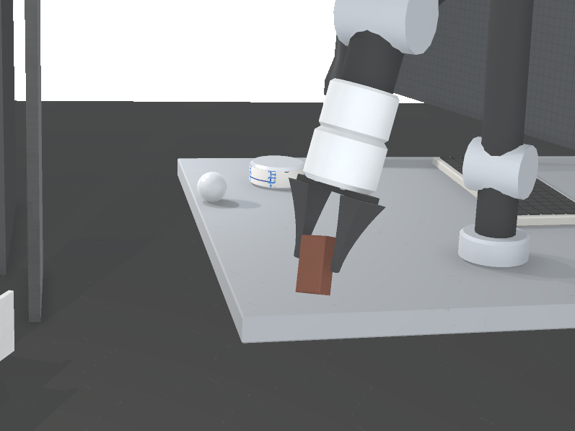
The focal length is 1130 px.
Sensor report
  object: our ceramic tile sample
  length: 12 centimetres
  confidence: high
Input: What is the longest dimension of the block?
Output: Somewhere around 5.2 centimetres.
